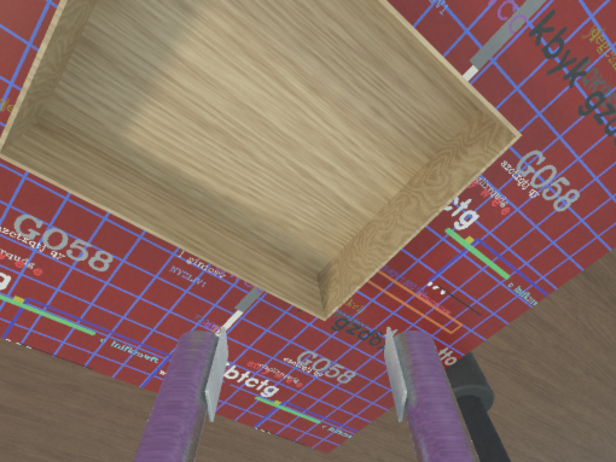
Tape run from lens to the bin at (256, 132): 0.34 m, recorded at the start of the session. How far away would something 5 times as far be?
1.7 m
